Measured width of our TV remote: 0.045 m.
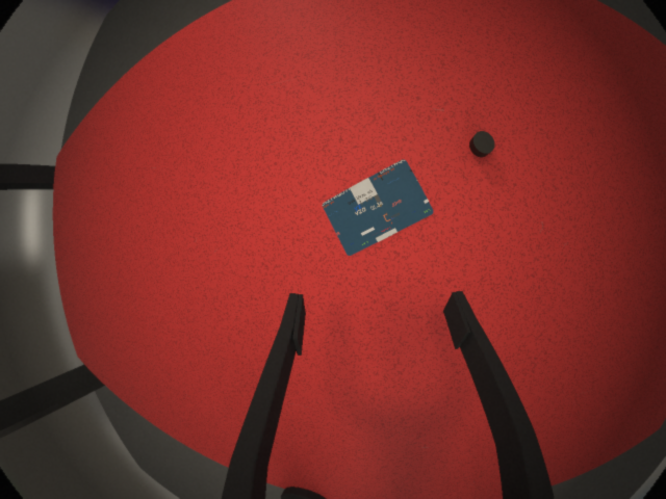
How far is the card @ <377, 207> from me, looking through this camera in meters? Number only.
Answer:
0.21
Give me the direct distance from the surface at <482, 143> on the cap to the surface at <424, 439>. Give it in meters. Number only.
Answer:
0.319
